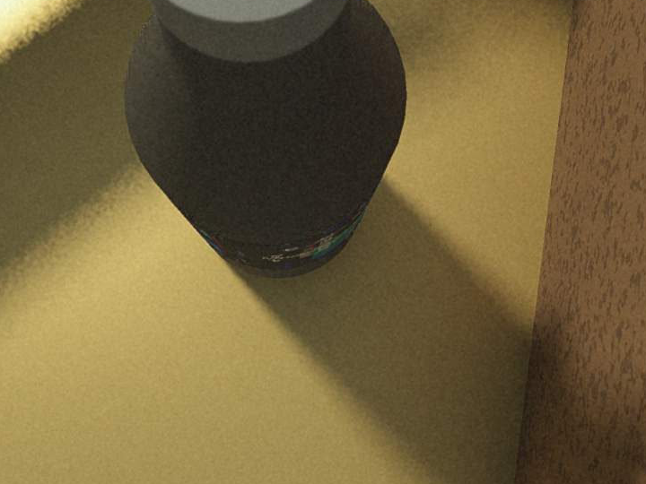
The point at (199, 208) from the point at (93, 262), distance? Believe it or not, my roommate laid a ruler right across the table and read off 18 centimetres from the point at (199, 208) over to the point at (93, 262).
18 centimetres.

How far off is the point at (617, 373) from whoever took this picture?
~29.8 centimetres.

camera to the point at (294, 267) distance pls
~36.5 centimetres.

